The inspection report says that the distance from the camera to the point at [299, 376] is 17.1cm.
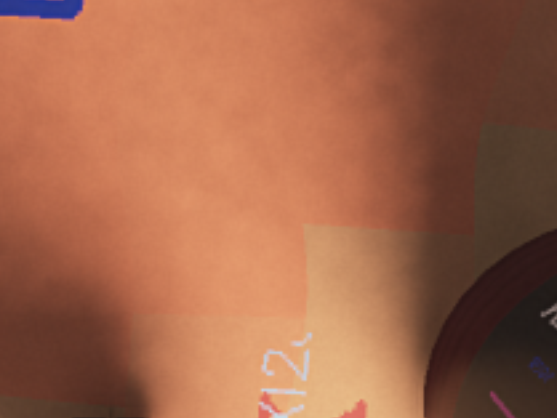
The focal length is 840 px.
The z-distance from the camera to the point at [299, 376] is 17.1cm.
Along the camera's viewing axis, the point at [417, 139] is 16.2cm out.
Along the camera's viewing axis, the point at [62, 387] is 16.6cm out.
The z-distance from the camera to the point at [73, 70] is 15.1cm.
